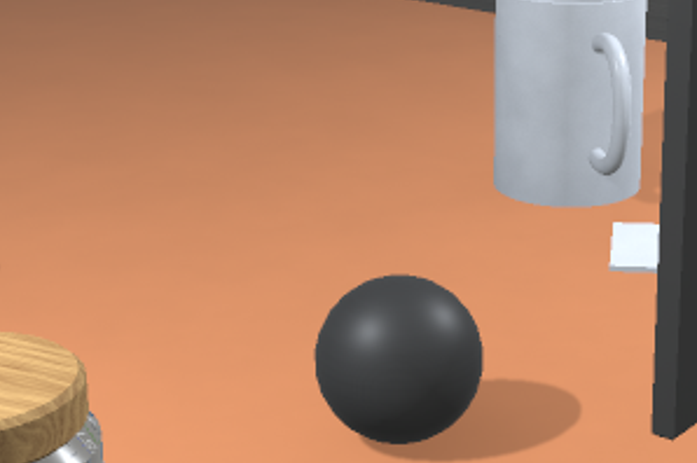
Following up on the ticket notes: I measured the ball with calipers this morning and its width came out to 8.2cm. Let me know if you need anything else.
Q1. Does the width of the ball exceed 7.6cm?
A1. yes

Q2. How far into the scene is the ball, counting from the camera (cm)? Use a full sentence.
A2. The camera sees the ball at a depth of 87.9cm.

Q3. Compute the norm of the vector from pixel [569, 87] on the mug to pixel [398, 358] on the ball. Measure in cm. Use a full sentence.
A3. As the crow flies, pixel [569, 87] on the mug to pixel [398, 358] on the ball is 42.2cm.

